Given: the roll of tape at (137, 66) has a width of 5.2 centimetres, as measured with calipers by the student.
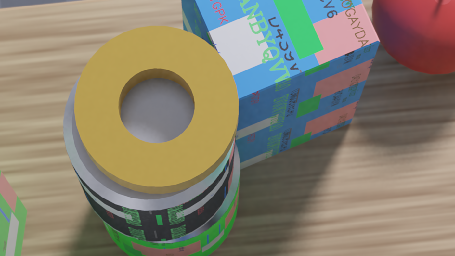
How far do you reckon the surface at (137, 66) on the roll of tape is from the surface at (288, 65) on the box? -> I get 6.2 centimetres.
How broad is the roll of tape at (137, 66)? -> It's 5.2 centimetres, as stated.
